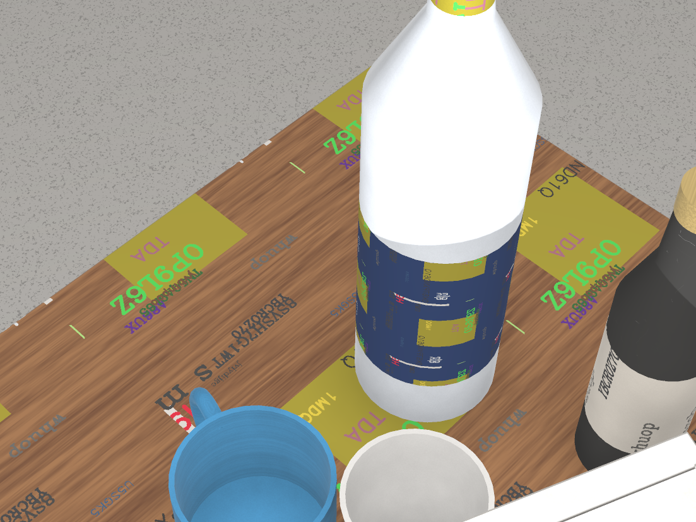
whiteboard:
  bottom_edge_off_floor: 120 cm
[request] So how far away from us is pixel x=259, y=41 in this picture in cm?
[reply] 193.7 cm
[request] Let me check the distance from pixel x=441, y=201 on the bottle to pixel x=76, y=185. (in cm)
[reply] 120.1 cm
